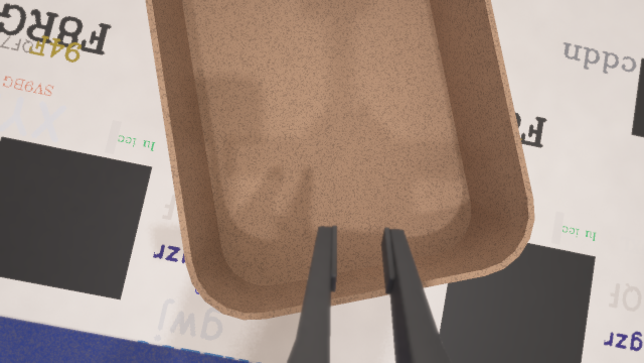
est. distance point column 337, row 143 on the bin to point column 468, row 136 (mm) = 85
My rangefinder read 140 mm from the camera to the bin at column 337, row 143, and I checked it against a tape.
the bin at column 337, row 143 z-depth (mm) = 140
